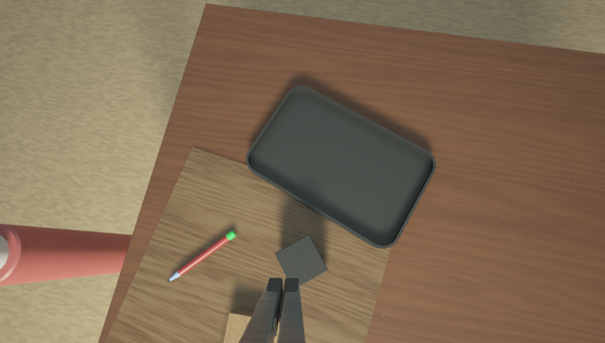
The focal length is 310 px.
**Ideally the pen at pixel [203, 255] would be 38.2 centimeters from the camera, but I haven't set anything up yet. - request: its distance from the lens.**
44.1 centimeters

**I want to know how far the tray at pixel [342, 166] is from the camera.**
47 centimeters

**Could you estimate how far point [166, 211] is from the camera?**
47 centimeters

